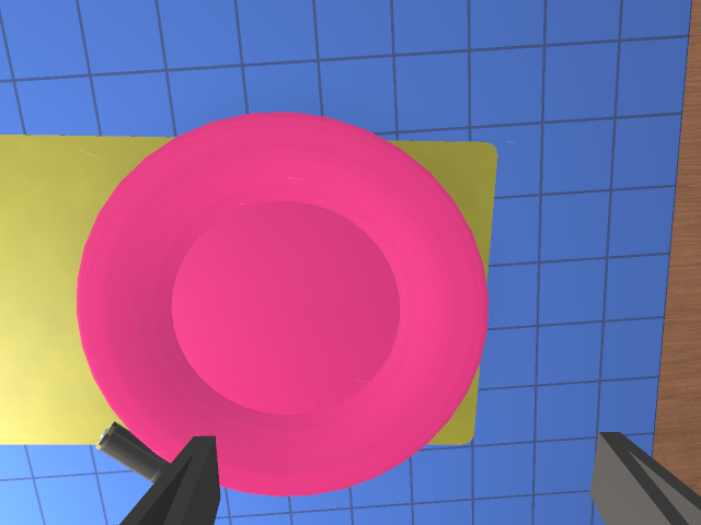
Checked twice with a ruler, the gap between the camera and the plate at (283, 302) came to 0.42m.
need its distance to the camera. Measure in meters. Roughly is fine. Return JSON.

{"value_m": 0.42}

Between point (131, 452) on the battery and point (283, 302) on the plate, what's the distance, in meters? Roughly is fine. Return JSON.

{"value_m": 0.15}

